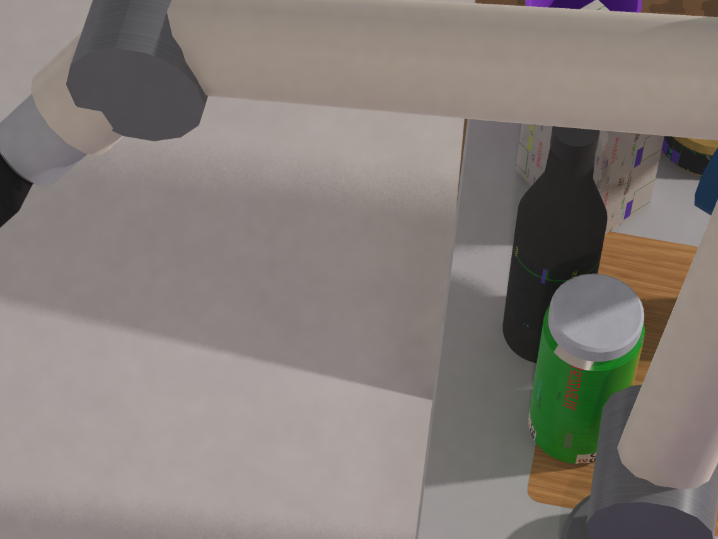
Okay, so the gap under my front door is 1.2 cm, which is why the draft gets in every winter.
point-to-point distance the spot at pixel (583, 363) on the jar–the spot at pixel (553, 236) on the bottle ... 8.9 cm.
